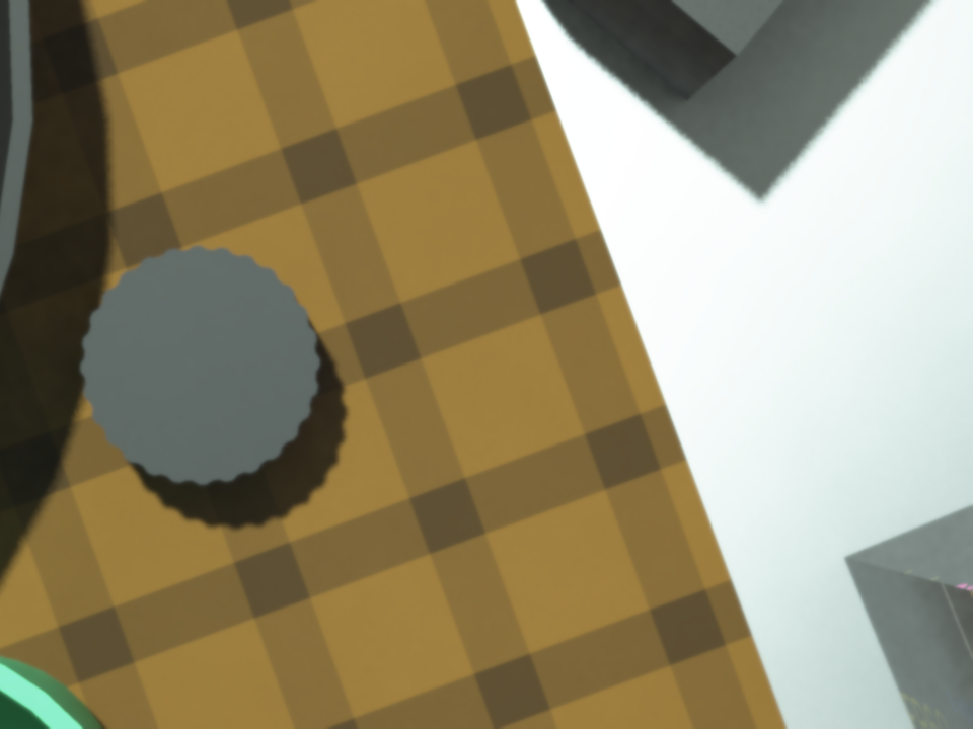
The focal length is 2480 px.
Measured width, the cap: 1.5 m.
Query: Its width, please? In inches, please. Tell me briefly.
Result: It looks closer to 1.5 inches, so I'd double-check that 1.5 m.
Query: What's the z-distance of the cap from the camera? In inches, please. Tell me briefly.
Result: 16 inches or so.
